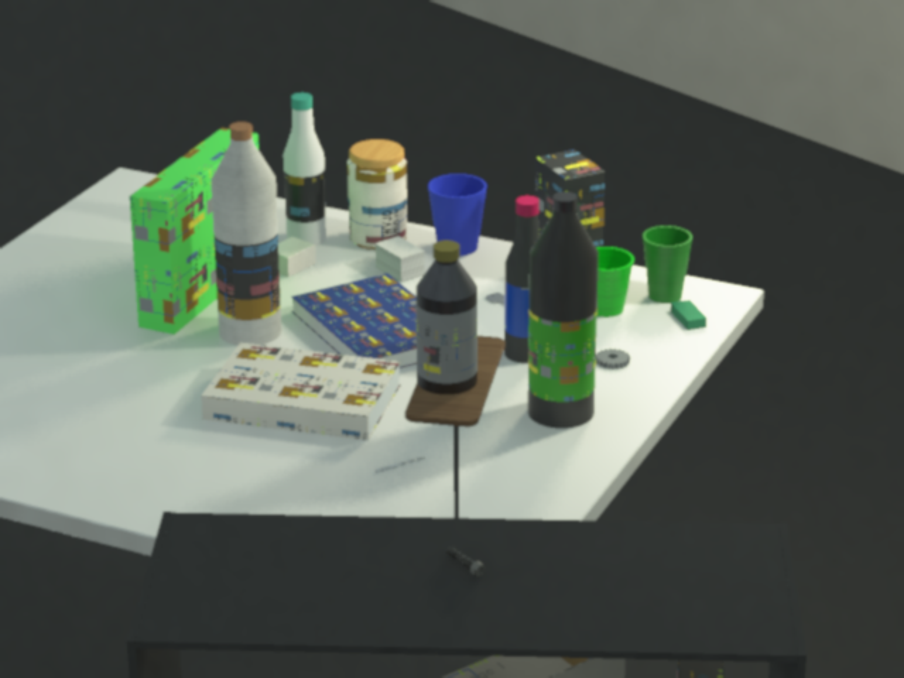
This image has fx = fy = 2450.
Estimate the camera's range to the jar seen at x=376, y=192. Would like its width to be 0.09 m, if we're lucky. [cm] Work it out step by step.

True size ≈ 8.4 cm
Endpoints: (349, 194), (406, 194)
Size in the image = 406 − 349 = 57 px
Depth = focal length × true size ÷ size in the image = 2450 × 8.4 ÷ 57 = 361.1 cm
